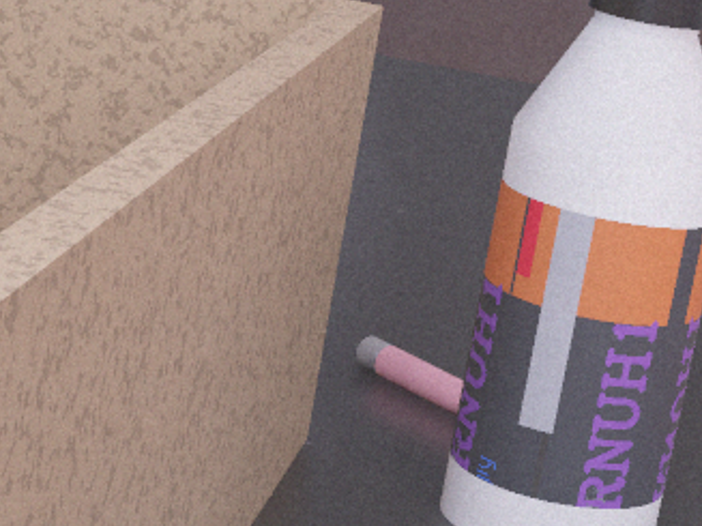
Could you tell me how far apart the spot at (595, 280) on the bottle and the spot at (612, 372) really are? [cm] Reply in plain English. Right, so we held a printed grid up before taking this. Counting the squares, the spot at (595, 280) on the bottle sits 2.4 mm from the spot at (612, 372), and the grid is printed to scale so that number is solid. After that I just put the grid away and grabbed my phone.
About 2.4 centimetres, going by the photo. Is 2.4 mm a typo?
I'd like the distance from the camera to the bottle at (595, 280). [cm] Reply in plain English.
That's 62.1 centimetres.
